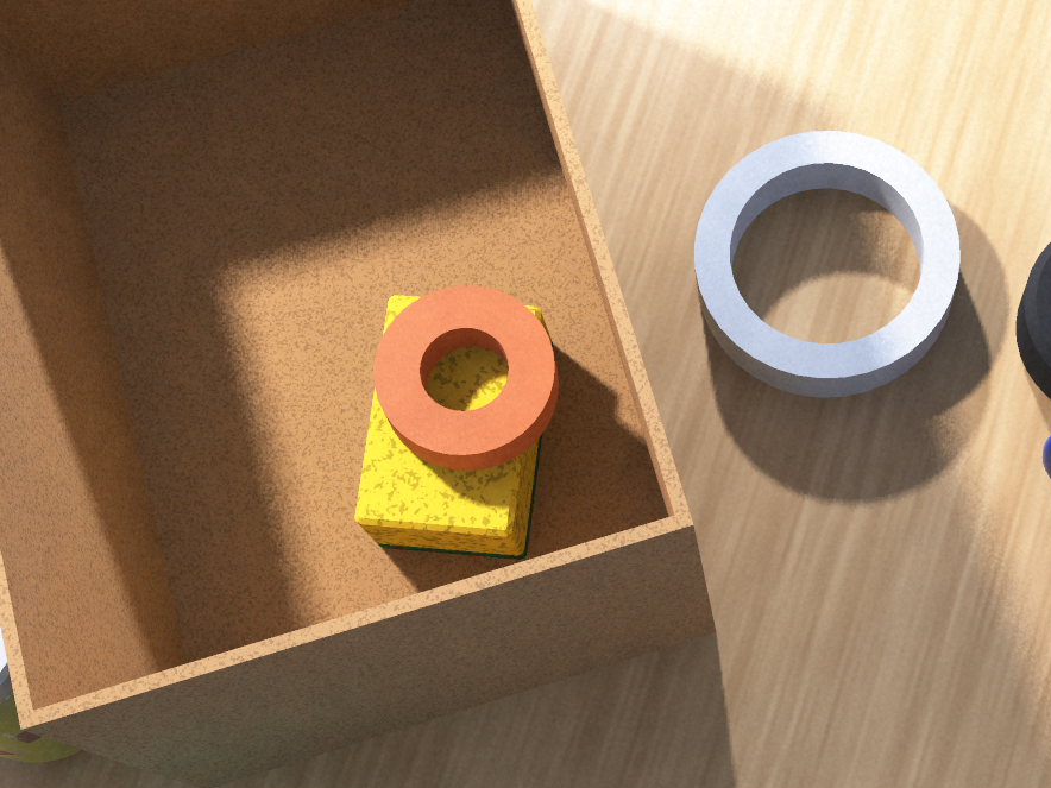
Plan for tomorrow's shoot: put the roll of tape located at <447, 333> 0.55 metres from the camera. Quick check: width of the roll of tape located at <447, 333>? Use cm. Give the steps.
Distance ≈ 65.5 cm
Endpoints: (387, 418), (547, 337)
Size in pixels = √((547 − 387)² + (418 − 337)²) = 179 px
Focal length ≈ 1820 px
True size = distance × size in pixels / focal length = 65.5 × 179 / 1820 = 6.4 cm
